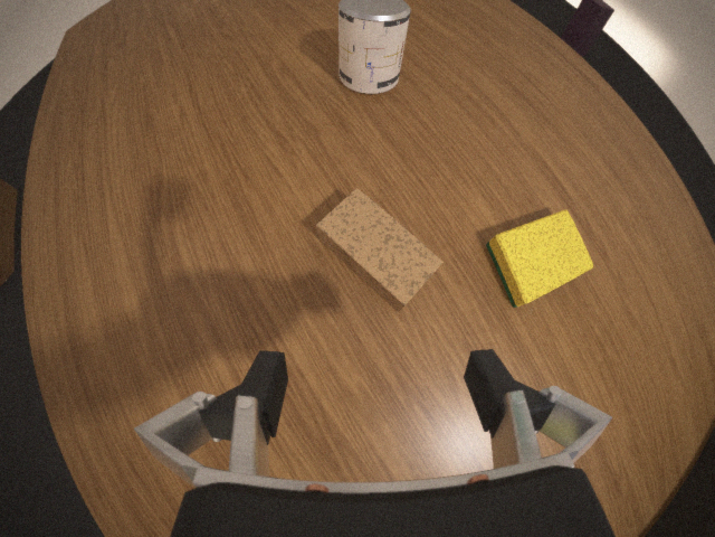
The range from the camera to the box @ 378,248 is 240 millimeters.
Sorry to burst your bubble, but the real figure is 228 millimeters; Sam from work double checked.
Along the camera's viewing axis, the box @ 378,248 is 228 millimeters out.
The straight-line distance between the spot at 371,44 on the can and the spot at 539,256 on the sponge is 250 millimeters.
